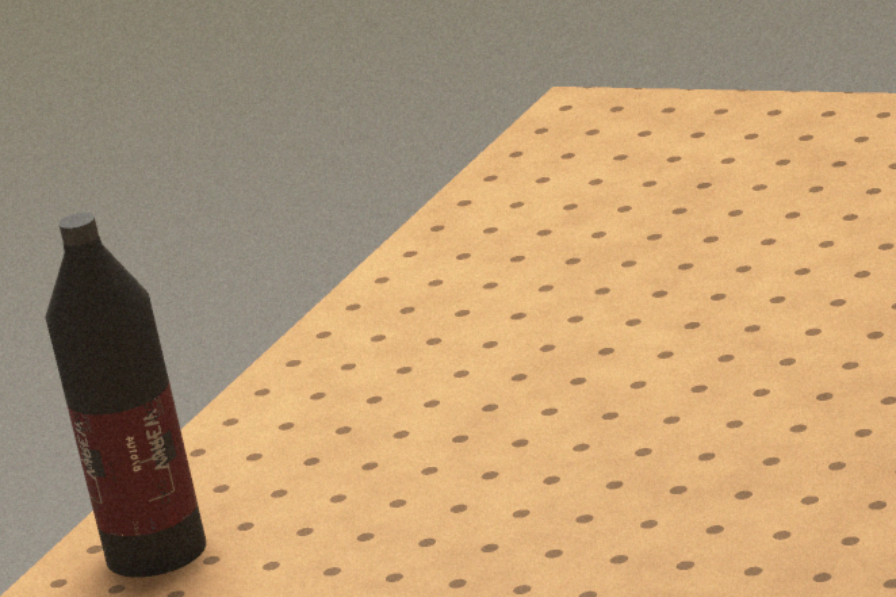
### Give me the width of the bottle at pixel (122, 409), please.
about 0.09 m

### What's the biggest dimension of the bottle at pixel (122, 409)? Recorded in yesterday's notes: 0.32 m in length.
0.32 m

